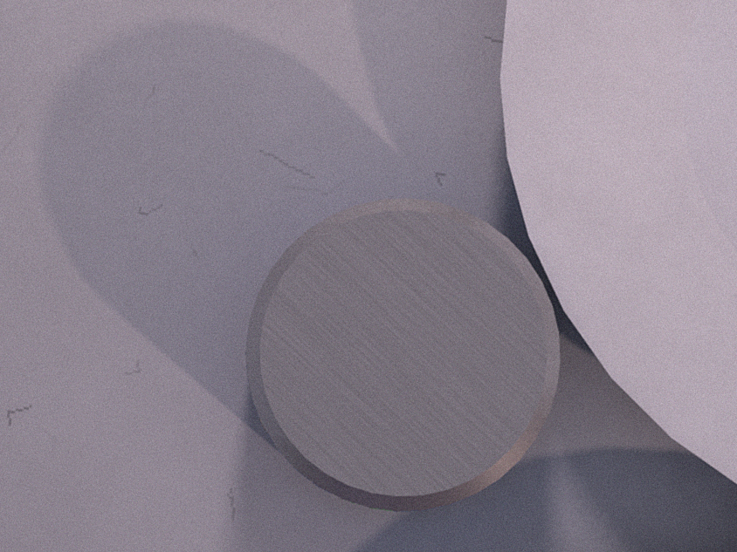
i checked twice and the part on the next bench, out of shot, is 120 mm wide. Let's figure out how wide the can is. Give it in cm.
8.4
